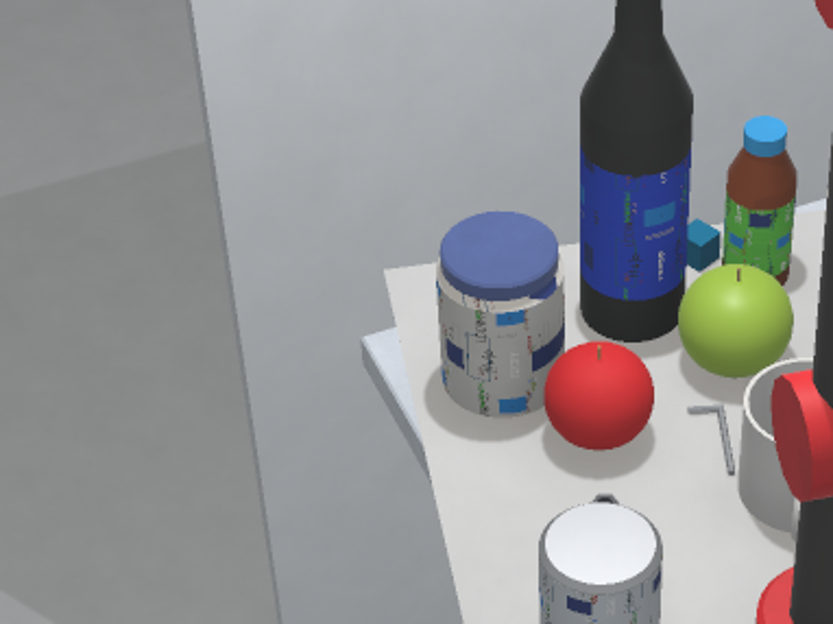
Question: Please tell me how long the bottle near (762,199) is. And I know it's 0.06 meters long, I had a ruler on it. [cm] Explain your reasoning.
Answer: Physical span ≈ 6.0 cm, as given
There's nothing to calculate: the length is 6.0 cm.
